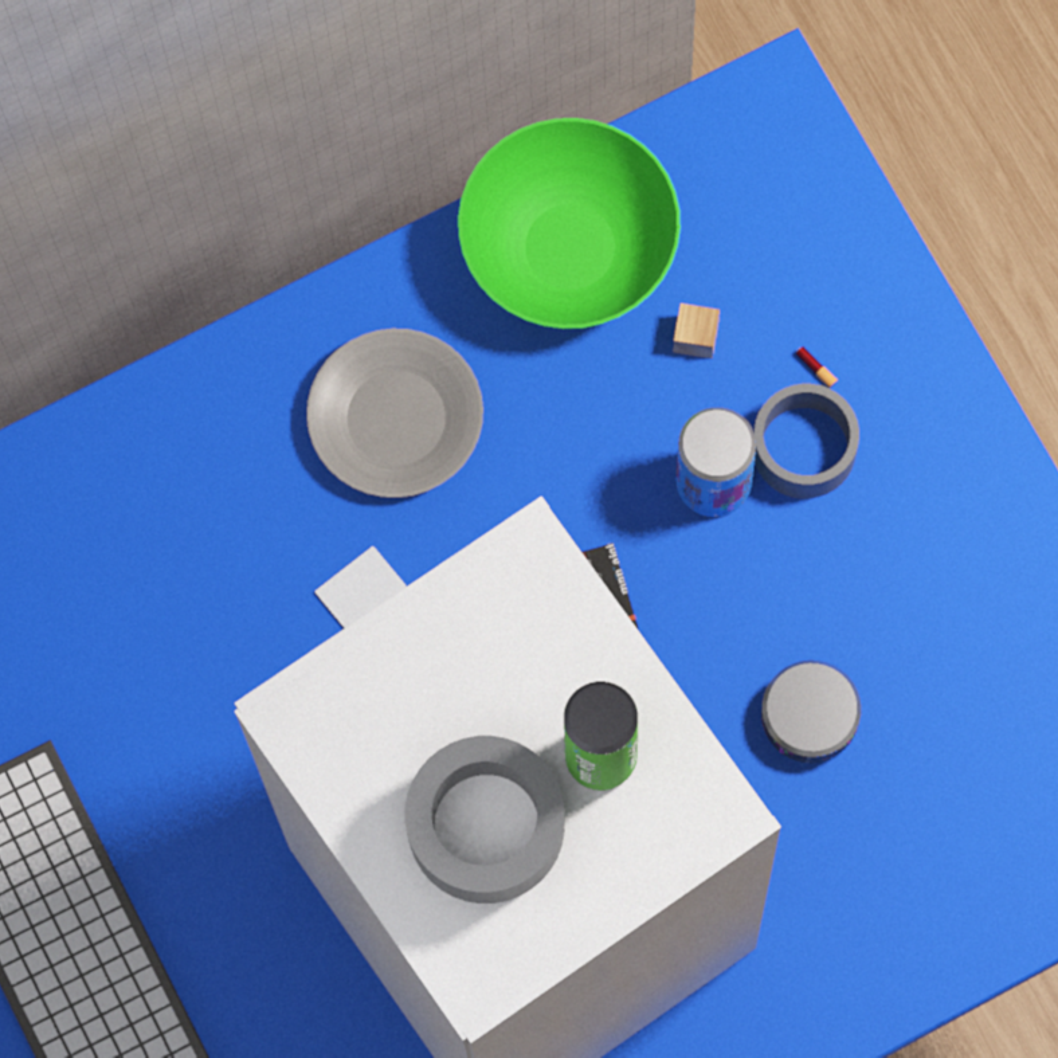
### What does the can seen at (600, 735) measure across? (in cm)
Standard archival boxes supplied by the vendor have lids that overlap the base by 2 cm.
Approx. 5 cm.

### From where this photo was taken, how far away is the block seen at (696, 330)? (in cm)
Approx. 364 cm.

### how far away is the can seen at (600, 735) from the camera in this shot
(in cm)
Approx. 289 cm.

